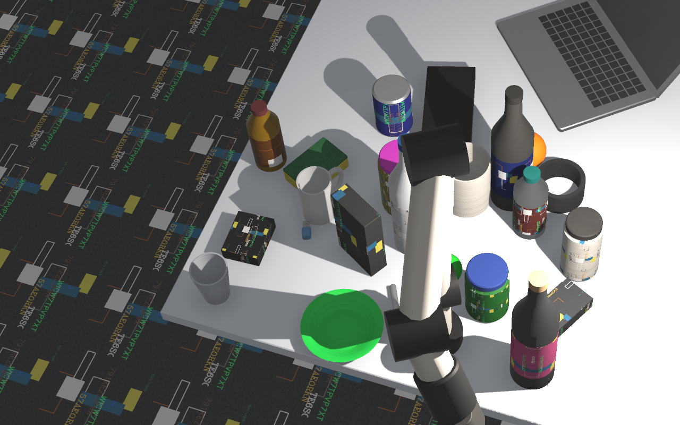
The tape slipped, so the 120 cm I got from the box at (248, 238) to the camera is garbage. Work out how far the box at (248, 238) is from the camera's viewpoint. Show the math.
True span ≈ 7.9 cm
Edges: (229, 230), (267, 246)
Span in pixels = √((267 − 229)² + (246 − 230)²) = 41 px
Focal length ≈ 1220 px
Distance from the camera = focal length × true span ÷ span in pixels = 1220 × 7.9 ÷ 41 = 235.1 cm
